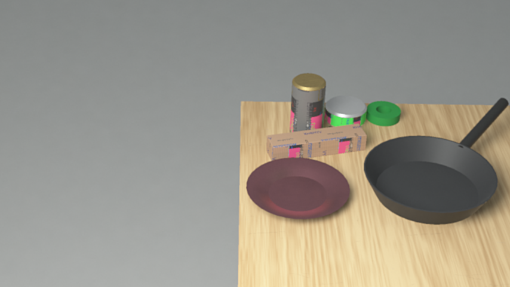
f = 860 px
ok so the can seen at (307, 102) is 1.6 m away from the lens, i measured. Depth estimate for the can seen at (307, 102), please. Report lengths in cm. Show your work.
Distance = 160.0 cm (your figure)
So the depth is 160.0 cm.
